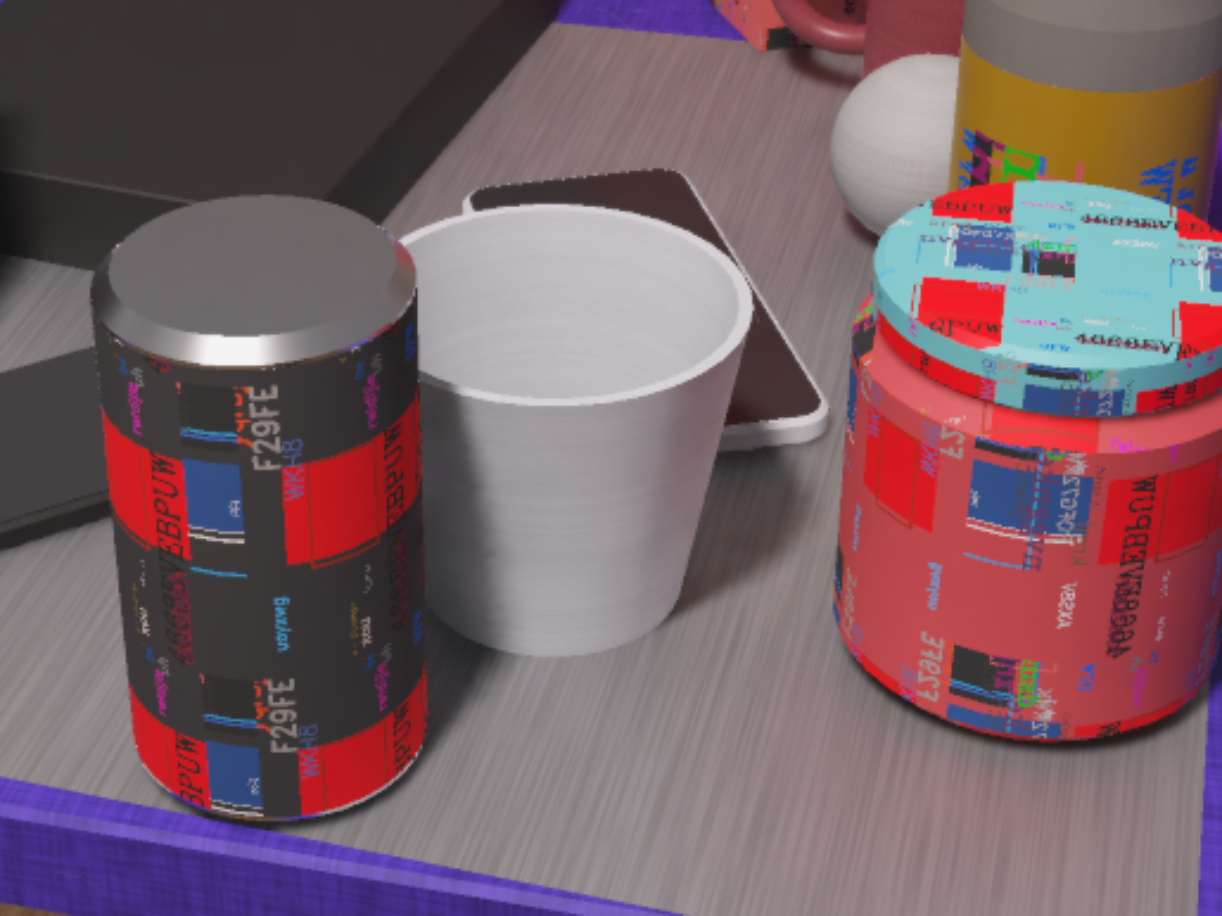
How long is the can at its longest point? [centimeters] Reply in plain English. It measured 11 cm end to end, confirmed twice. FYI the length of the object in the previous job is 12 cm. 11 cm end to end.
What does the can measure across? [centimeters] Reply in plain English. 5 cm wide.
